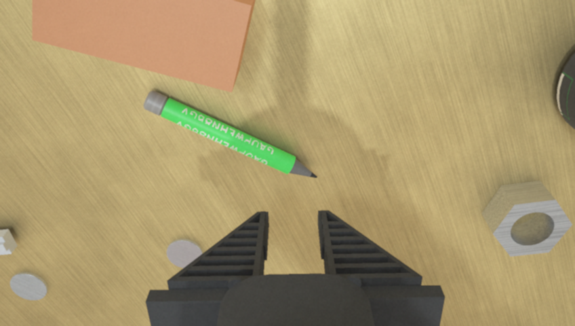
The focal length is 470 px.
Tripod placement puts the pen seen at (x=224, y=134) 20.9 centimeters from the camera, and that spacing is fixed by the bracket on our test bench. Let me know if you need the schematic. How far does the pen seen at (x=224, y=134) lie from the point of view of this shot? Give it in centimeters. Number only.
20.9

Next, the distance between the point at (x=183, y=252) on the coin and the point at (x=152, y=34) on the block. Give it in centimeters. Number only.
12.5

